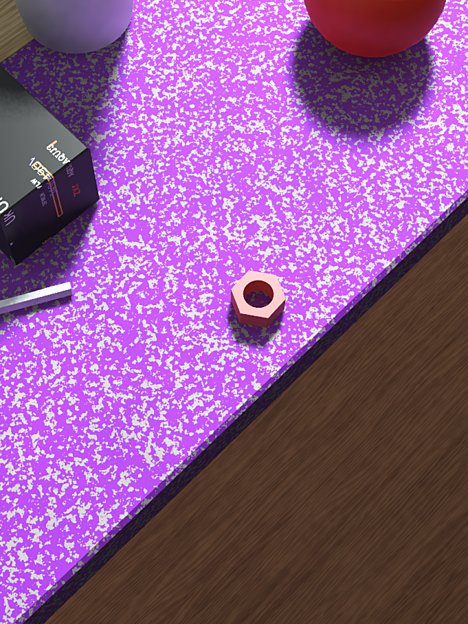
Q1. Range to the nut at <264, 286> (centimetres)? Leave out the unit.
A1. 44.5

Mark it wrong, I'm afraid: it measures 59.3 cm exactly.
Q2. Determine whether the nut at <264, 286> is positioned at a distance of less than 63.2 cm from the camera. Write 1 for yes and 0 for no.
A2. 1

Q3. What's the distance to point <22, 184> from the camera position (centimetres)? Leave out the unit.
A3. 56.1

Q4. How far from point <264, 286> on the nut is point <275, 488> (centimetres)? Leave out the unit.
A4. 90.7

